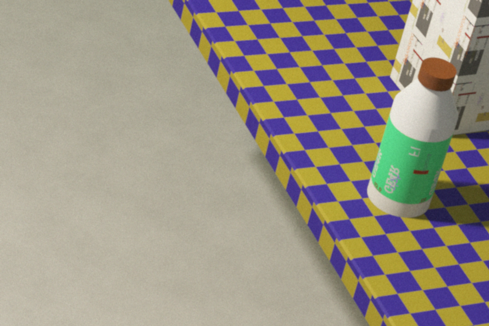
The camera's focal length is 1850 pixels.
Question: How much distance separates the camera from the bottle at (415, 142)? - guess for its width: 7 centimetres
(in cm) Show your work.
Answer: Real span ~ 5.5 cm
Opposite edges: (386, 126), (448, 146)
Span in the image = sqrt((448 - 386)**2 + (146 - 126)**2) = 65 px
Distance = focal length * real span / span in the image = 1850 * 5.5 / 65 = 156.5 cm
